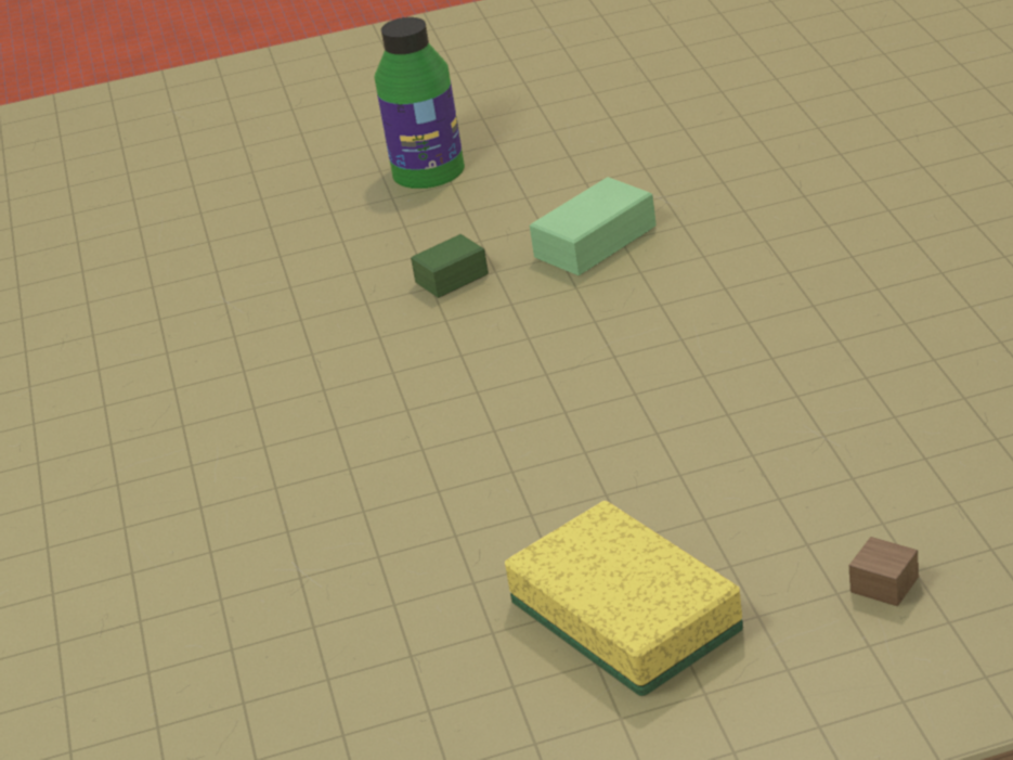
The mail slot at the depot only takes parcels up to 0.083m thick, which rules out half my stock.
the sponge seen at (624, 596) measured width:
0.072m
